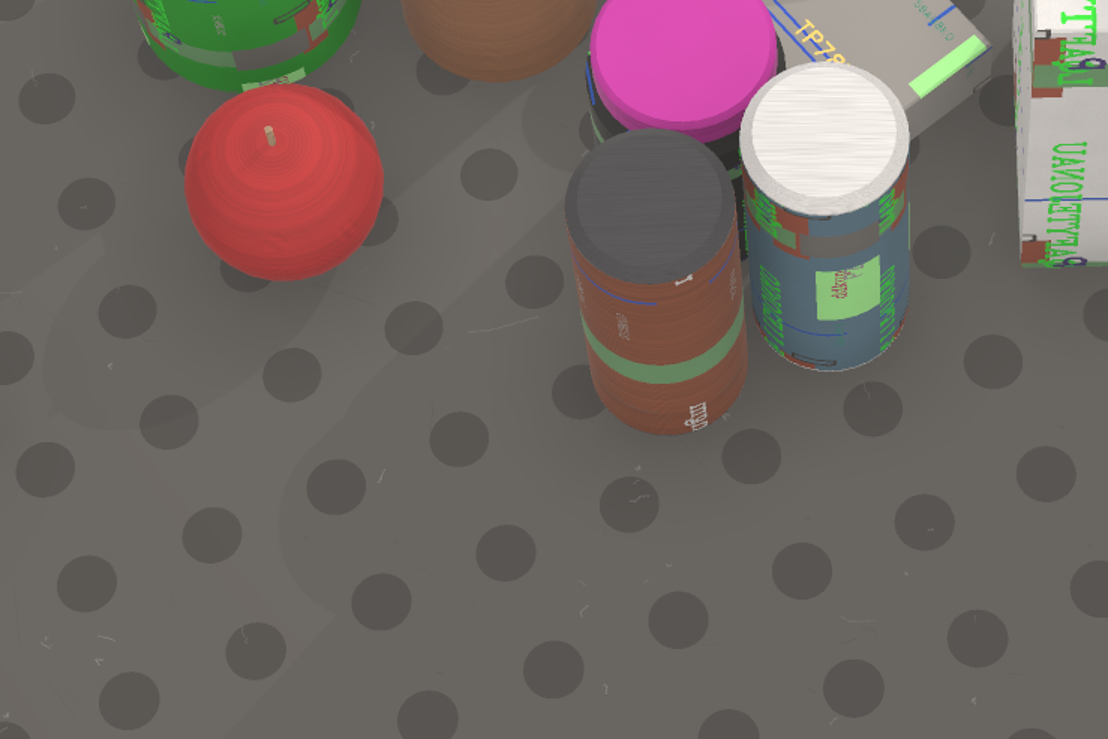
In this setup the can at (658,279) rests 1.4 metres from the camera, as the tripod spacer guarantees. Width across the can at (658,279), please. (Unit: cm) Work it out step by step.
Distance ≈ 140.0 cm (given)
Edges: (577, 291), (741, 272)
Span in pixels = √((741 − 577)² + (291 − 272)²) = 165 px
Focal length ≈ 4340 px
Real span = distance × span in pixels ÷ focal length = 140.0 × 165 ÷ 4340 = 5.3 cm
